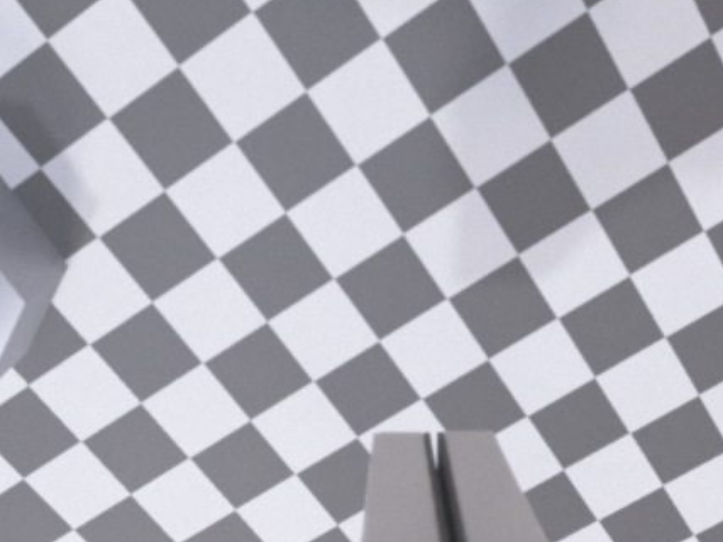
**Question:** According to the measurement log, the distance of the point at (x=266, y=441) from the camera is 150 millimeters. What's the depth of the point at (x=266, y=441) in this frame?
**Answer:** 150 millimeters from the camera.

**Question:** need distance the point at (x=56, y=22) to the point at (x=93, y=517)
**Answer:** Straight line: 108 millimeters.

